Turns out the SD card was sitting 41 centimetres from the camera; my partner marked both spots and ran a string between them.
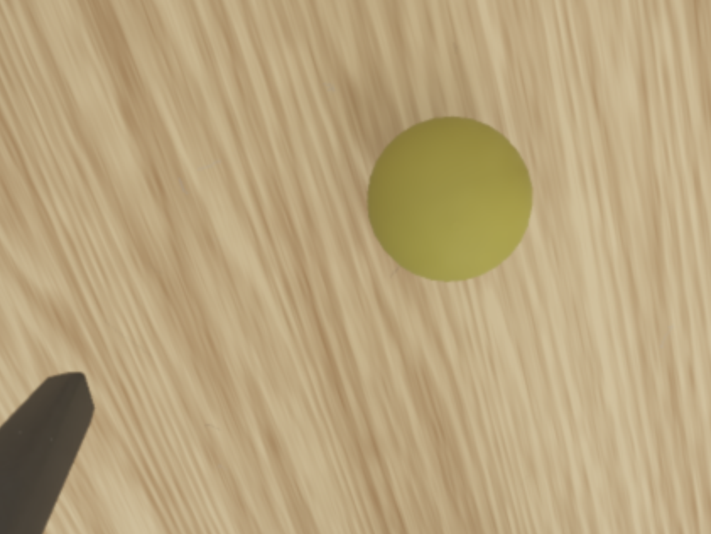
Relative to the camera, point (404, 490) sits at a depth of 26 centimetres.
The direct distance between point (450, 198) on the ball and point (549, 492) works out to 13 centimetres.
